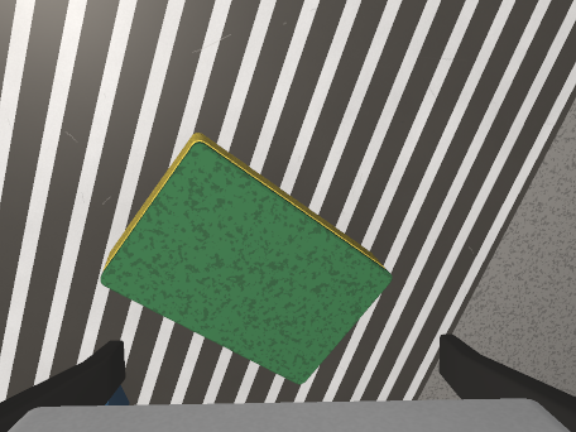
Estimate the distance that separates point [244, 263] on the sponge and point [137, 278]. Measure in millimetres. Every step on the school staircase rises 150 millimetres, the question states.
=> About 45 millimetres.
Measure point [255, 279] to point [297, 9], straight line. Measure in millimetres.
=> About 116 millimetres.
